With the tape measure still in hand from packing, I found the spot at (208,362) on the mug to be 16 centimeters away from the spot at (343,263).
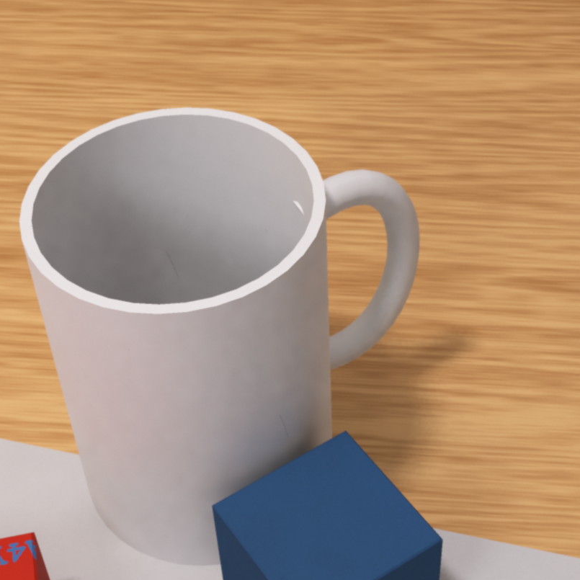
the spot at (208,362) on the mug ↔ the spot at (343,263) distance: 16 centimeters
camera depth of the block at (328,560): 33 centimeters
